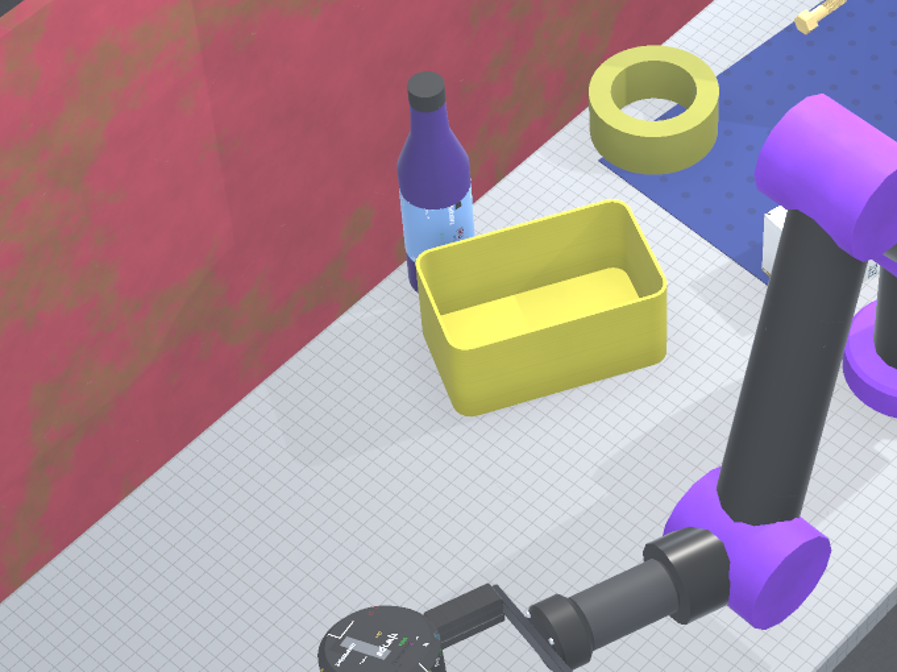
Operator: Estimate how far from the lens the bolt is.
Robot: Around 2.46 m
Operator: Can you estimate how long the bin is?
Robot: Around 0.2 m
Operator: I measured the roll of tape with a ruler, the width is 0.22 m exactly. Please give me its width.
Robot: 0.22 m
